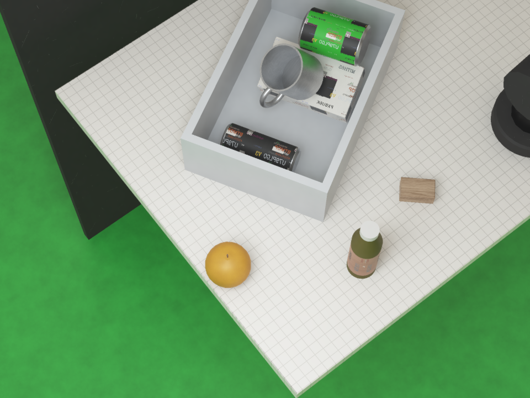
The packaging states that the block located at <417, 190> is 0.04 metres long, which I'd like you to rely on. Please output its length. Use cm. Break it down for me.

Actual size ~ 4.0 cm (your figure)
There's nothing to calculate: the length is 4.0 cm.
